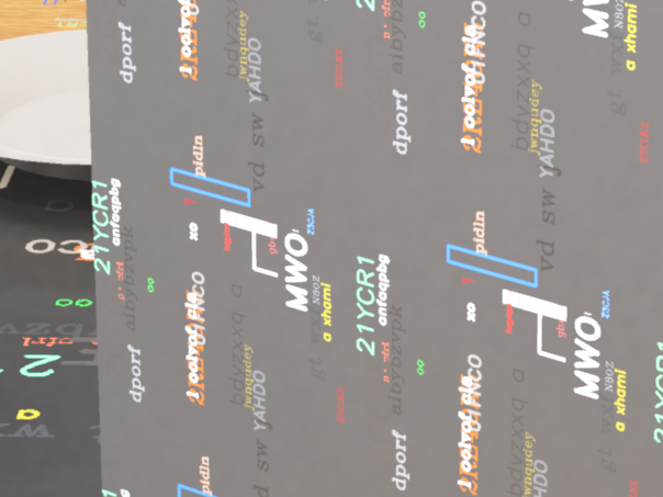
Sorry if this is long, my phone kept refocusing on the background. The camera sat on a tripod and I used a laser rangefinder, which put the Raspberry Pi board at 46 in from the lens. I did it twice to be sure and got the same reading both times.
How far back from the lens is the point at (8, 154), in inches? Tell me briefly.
The point at (8, 154) sits 39.9 in from the camera.
